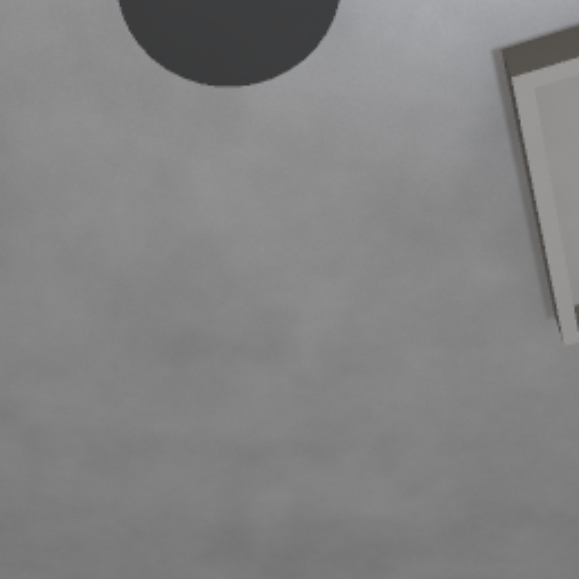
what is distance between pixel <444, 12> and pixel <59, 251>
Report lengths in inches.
It's about 6 in.
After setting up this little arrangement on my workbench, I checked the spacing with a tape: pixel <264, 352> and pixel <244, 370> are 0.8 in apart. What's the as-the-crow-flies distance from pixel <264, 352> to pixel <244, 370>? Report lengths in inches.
I get 0.8 in.
